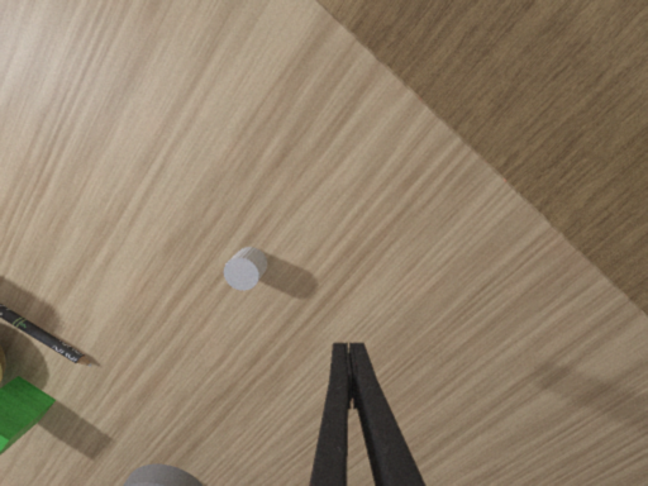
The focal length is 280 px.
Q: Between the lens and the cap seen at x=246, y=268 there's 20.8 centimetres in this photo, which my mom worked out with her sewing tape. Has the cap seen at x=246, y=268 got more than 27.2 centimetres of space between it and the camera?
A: No.
